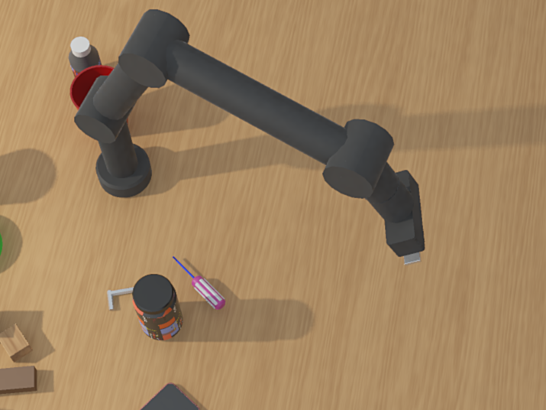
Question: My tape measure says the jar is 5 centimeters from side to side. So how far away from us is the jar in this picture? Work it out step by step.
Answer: Actual span = 5.0 cm, as given
Opposite edges: (136, 312), (178, 301)
Span in the image = √((178 - 136)² + (312 - 301)²) = 43 px
Focal length ≈ 1070 px
Depth = focal length × actual span / span in the image = 1070 × 5.0 / 43 = 124.4 cm
